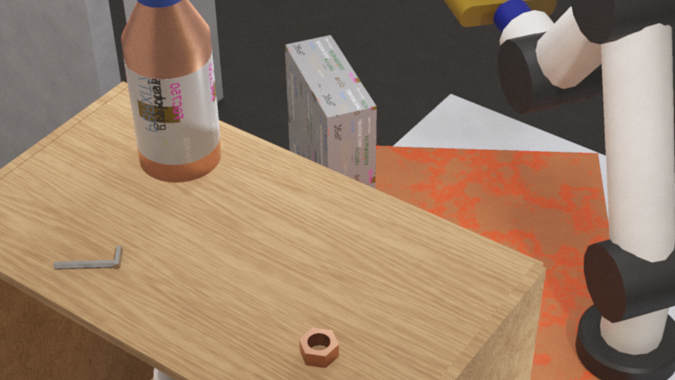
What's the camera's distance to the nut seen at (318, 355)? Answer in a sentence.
The range from the camera to the nut seen at (318, 355) is 660 millimeters.
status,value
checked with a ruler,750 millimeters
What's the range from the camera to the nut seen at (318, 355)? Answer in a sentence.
Measured from the camera, the nut seen at (318, 355) is 750 millimeters away.
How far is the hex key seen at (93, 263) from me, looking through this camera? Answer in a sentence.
Measured from the camera, the hex key seen at (93, 263) is 823 millimeters away.
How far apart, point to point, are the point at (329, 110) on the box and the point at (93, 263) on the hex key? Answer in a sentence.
Between the point at (329, 110) on the box and the point at (93, 263) on the hex key, the distance is 896 millimeters.
